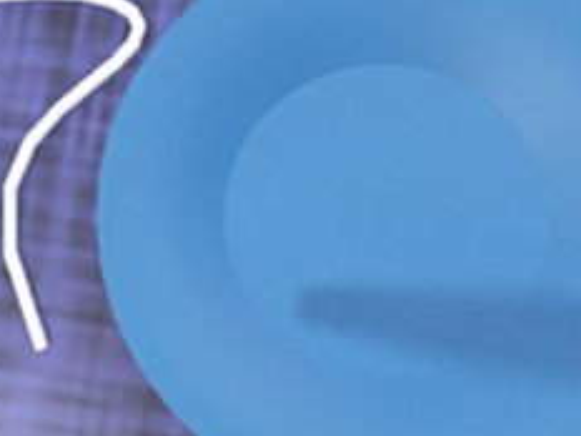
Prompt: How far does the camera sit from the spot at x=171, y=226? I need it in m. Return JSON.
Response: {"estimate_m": 0.23}

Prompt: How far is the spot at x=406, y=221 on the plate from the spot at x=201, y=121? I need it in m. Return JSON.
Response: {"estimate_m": 0.059}

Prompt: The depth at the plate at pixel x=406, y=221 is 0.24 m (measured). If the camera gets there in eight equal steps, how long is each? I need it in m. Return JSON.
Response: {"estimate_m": 0.03}

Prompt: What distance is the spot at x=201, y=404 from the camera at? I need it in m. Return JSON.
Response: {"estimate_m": 0.219}

